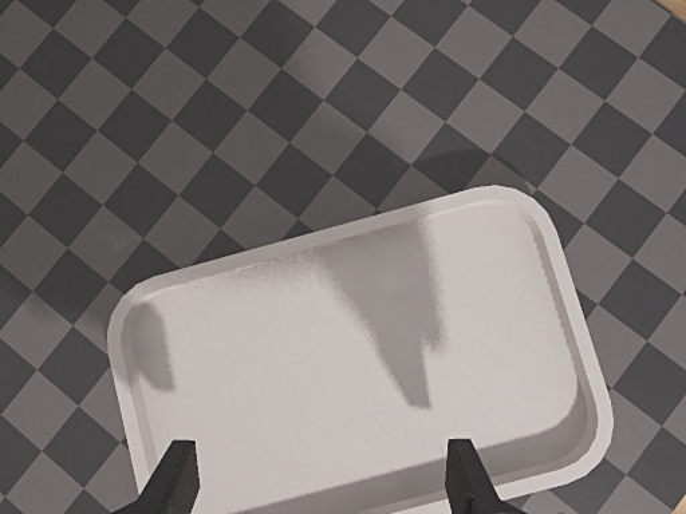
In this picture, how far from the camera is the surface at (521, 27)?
approximately 20.5 cm
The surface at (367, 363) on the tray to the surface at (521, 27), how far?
approximately 14.6 cm
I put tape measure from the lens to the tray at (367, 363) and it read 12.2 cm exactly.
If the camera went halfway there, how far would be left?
6.1 cm
